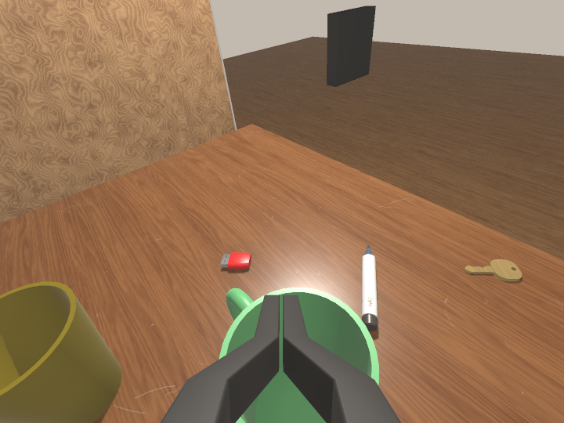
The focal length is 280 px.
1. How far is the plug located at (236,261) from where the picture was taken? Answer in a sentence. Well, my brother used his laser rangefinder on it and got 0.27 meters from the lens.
That's 0.27 meters.
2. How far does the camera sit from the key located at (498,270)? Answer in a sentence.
That's 0.242 meters.
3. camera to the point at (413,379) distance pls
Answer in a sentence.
The camera is 0.187 meters from the point at (413,379).
